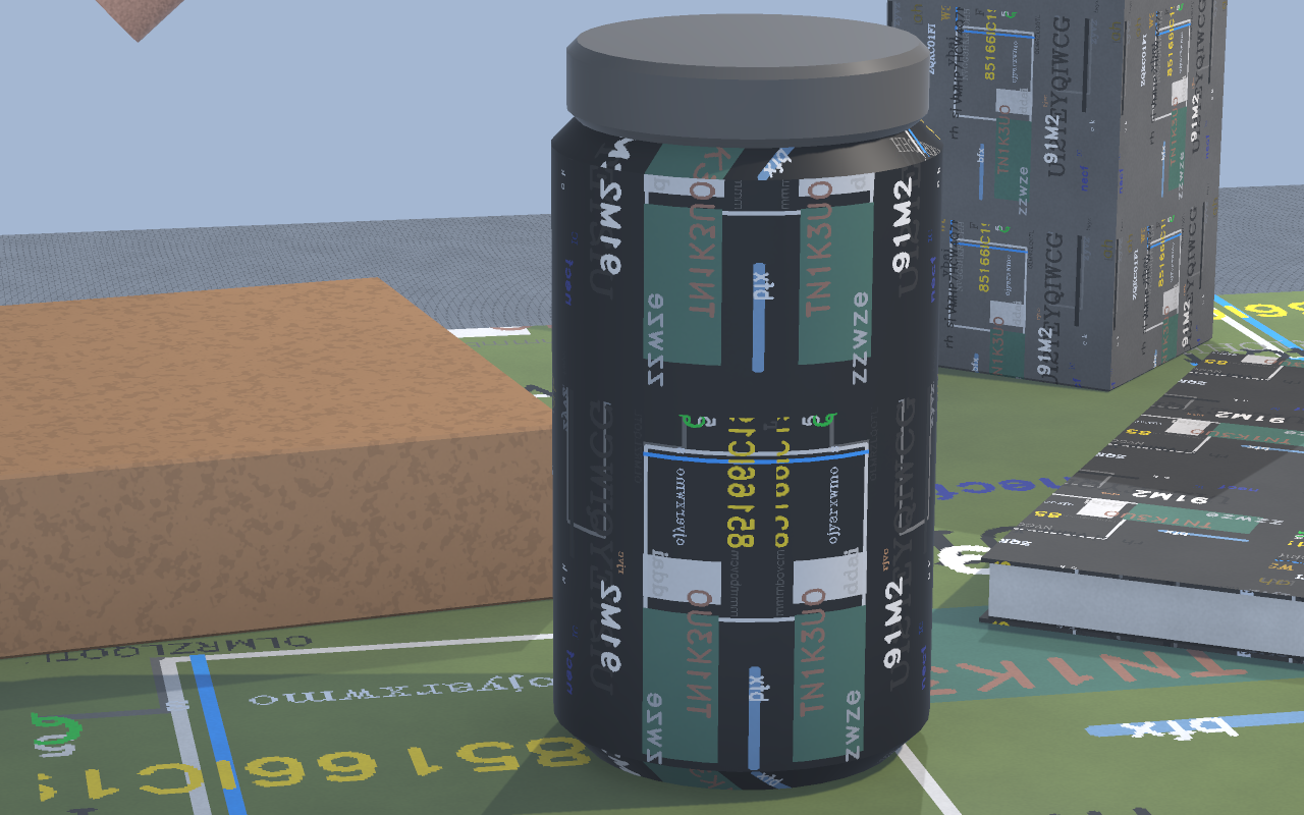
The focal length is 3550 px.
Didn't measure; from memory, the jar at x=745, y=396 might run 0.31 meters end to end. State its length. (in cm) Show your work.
Distance from the camera ≈ 69.2 cm
Edge pixels: (747, 13), (747, 790)
Size in the image = 790 - 13 = 777 px
Physical size = distance from the camera × size in the image / focal length = 69.2 × 777 / 3550 = 15.1 cm
